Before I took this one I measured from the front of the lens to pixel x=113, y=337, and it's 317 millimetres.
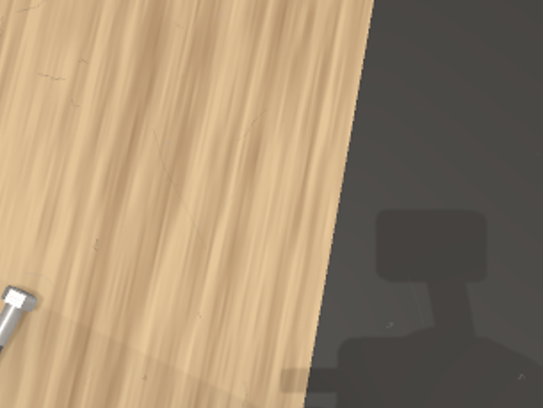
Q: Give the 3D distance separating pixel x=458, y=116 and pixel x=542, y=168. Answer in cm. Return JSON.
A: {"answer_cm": 4.4}
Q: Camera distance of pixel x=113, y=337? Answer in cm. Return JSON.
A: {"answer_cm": 31.7}
